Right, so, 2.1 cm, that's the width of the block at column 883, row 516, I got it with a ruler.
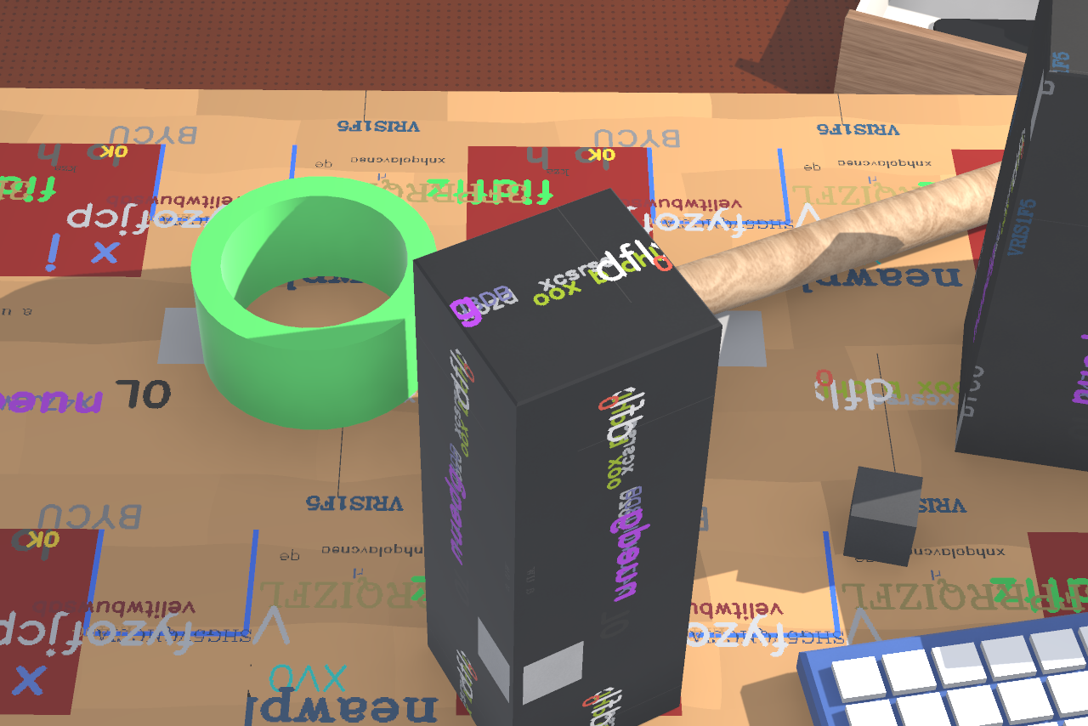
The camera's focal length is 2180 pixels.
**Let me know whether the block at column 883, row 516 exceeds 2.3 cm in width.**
no

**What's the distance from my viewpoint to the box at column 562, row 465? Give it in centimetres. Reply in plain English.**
The range from the camera to the box at column 562, row 465 is 54.7 cm.

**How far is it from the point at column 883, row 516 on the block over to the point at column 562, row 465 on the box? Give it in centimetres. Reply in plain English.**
Going straight from the point at column 883, row 516 on the block to the point at column 562, row 465 on the box covers 17.8 cm.

